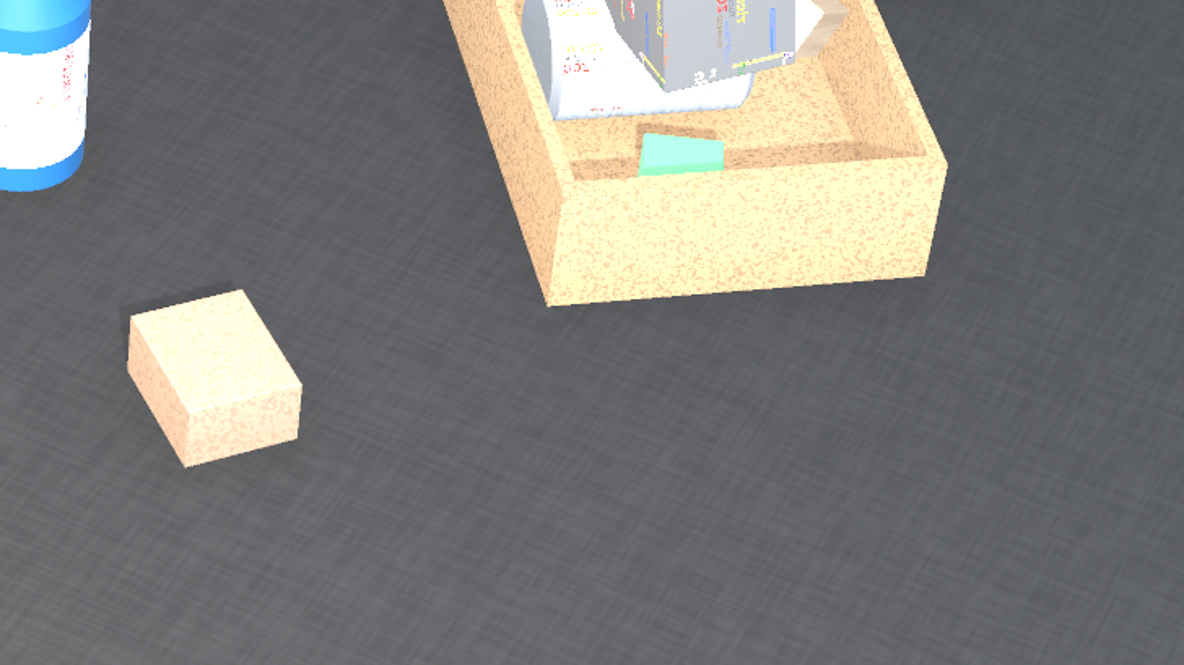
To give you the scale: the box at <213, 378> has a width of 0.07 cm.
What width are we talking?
It looks closer to 0.07 m, so I'd double-check that 0.07 cm.
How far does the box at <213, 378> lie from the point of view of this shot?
2.15 m
